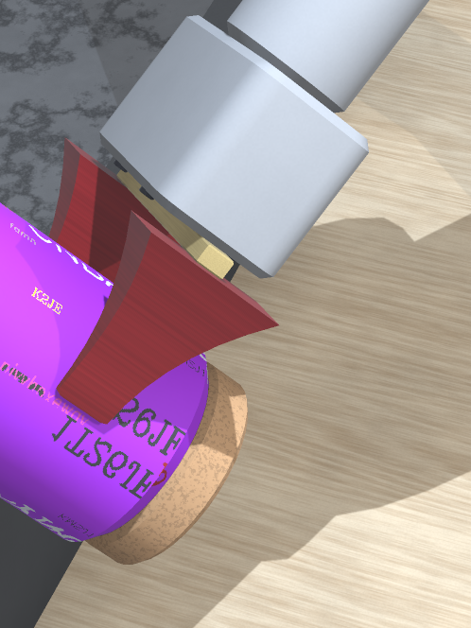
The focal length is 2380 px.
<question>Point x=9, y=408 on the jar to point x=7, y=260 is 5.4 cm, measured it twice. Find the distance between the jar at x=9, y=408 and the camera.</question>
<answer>87.1 cm</answer>
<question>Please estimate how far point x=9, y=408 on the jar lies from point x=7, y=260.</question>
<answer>5.4 cm</answer>
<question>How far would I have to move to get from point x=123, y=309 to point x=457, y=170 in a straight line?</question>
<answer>66 cm</answer>
